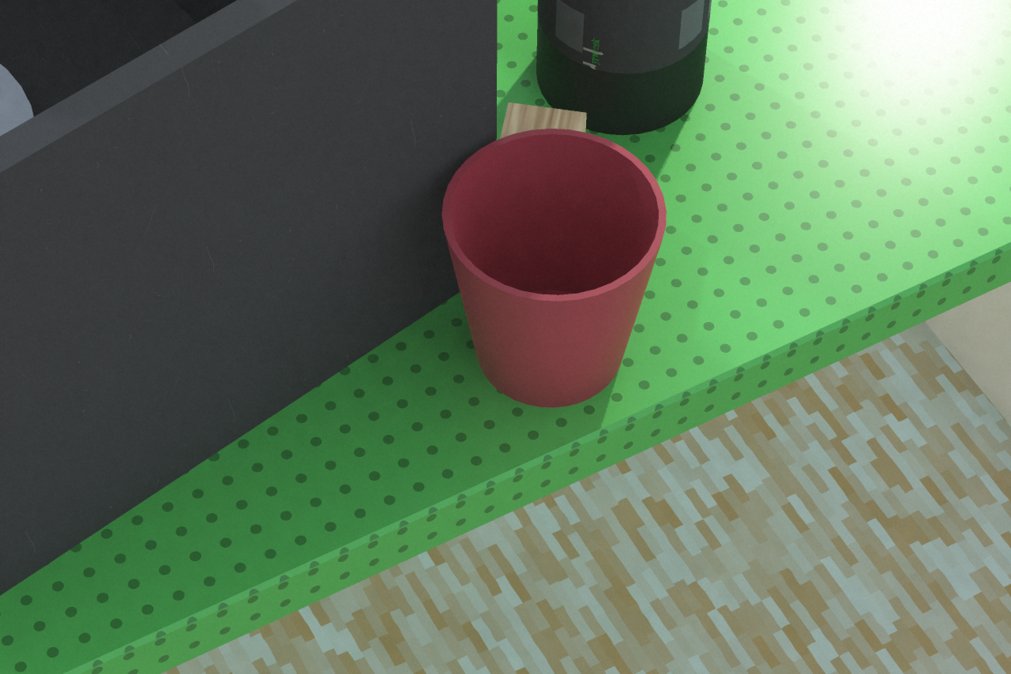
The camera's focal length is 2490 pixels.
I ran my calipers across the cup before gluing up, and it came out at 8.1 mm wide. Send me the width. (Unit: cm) It looks closer to 8.1 centimeters, so I'd double-check that 8.1 mm.
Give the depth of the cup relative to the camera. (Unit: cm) 103.4 centimeters
